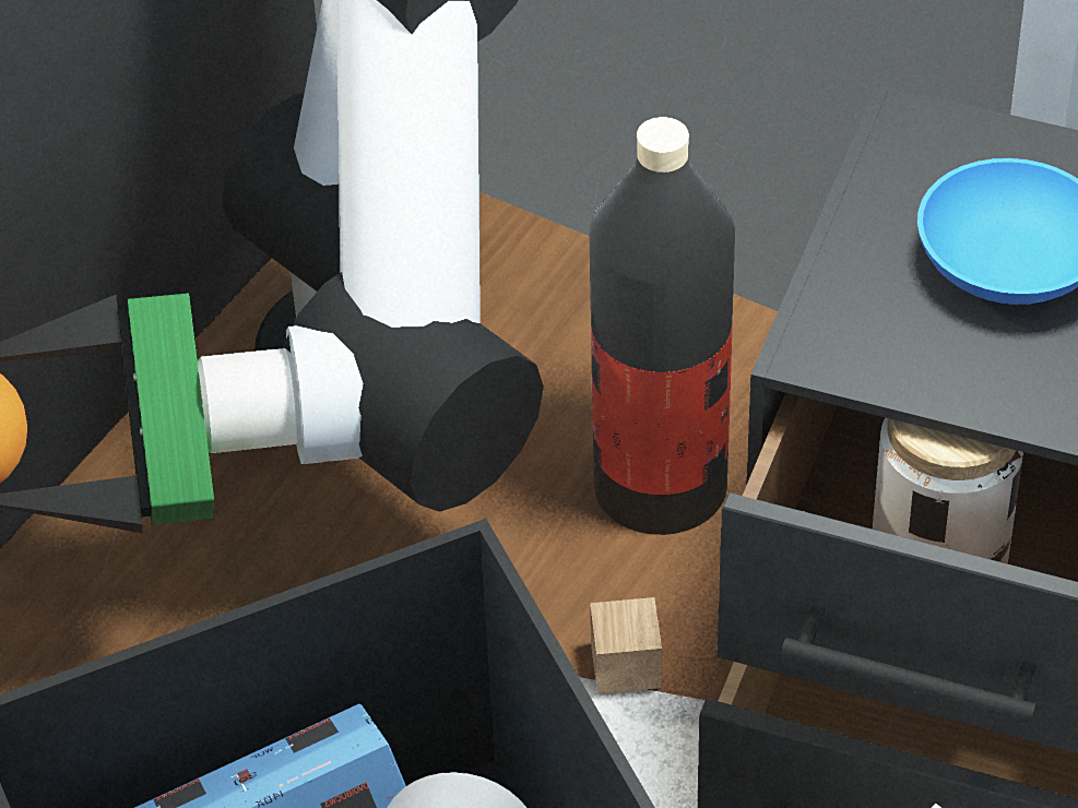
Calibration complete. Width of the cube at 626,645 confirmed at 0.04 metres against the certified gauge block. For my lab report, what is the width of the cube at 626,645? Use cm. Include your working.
Physical span ≈ 4.0 cm (given)
No estimate is needed, so the answer is 4.0 cm.
